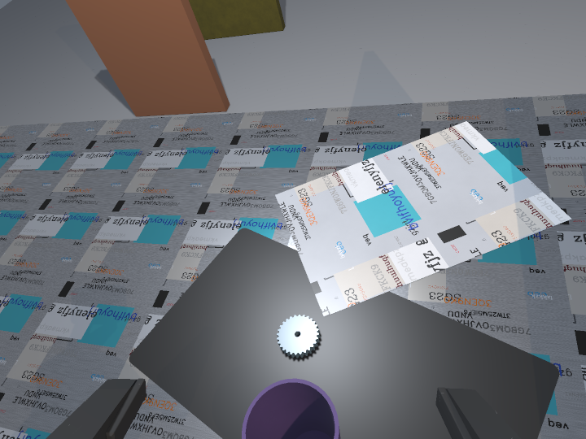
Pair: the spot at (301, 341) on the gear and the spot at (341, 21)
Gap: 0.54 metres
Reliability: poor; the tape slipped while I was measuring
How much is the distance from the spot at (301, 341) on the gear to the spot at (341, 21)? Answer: 2.619 metres
